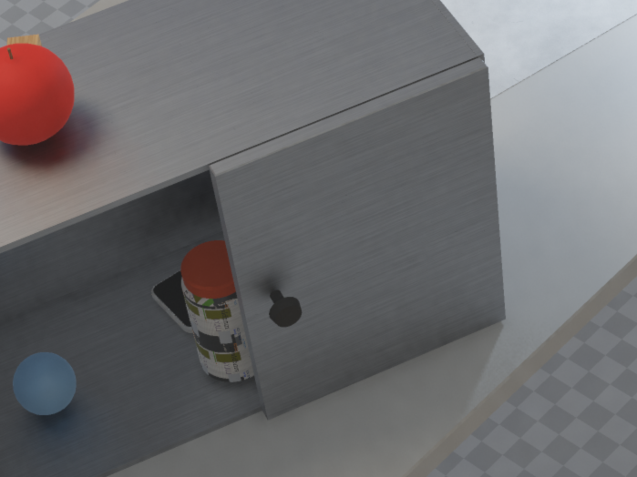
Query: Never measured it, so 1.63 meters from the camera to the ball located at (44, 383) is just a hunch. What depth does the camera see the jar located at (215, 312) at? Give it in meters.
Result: 1.7 meters
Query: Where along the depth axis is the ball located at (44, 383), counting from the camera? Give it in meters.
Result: 1.74 meters
